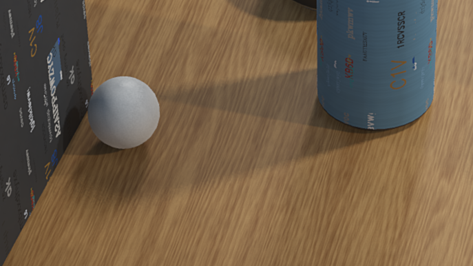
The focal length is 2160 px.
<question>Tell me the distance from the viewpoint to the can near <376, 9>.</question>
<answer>roughly 1144 millimetres</answer>
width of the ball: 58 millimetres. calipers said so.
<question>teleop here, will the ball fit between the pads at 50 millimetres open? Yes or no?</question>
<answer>no</answer>
